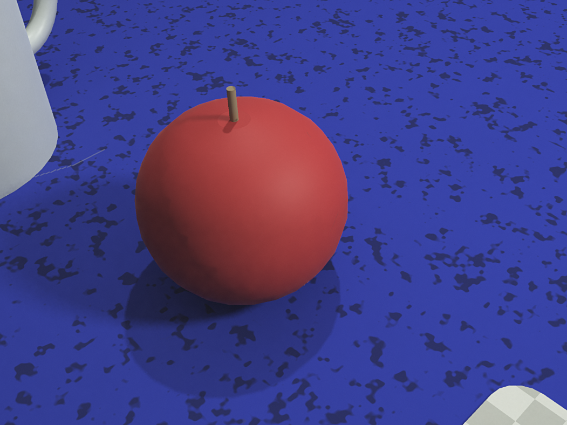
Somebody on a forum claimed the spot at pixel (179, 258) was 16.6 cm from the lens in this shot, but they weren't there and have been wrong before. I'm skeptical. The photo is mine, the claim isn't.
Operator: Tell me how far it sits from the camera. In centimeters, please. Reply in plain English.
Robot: Close to 19.2 cm.
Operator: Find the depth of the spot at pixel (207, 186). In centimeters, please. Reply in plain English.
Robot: I'd say 18.4 cm.
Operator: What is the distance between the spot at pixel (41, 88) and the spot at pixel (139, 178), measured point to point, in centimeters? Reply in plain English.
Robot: It's about 10.3 cm.
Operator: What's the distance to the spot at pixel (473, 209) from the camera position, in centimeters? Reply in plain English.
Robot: It's roughly 25.2 cm from the lens.
